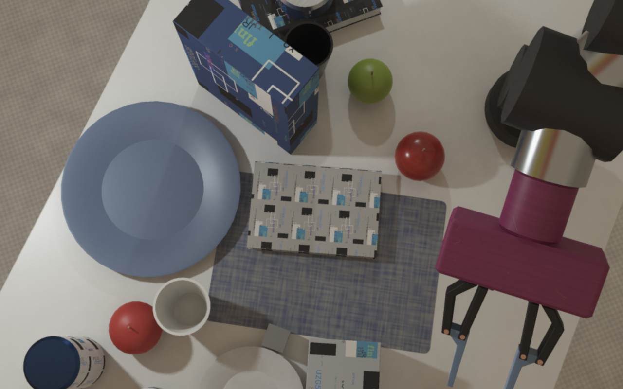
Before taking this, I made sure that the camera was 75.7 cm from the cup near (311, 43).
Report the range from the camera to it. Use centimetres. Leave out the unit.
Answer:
75.7
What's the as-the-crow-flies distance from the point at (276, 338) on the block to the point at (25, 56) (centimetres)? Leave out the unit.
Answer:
102.1
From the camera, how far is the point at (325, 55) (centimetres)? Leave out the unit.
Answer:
75.1
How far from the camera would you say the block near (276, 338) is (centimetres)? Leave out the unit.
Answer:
70.7
